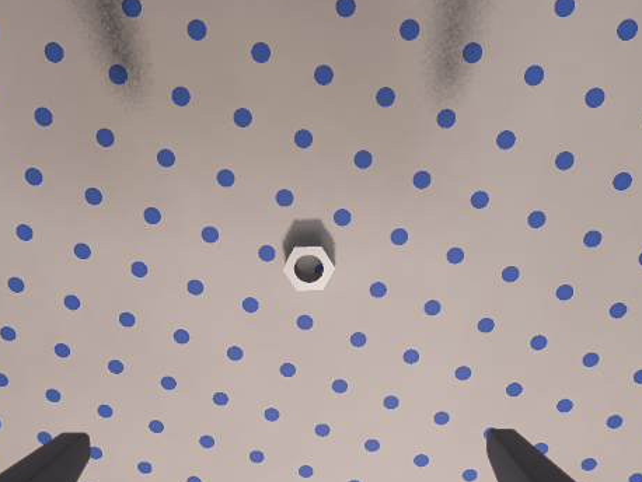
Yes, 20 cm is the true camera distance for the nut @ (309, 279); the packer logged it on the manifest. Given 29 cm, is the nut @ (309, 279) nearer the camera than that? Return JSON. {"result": true}
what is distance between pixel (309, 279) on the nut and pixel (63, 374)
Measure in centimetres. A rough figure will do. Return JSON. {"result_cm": 13}
